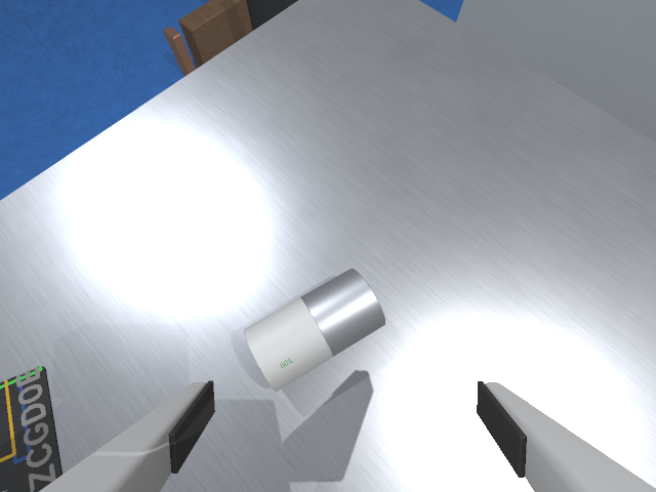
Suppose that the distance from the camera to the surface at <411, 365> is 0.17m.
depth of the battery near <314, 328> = 0.15m
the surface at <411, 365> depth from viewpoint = 0.17m
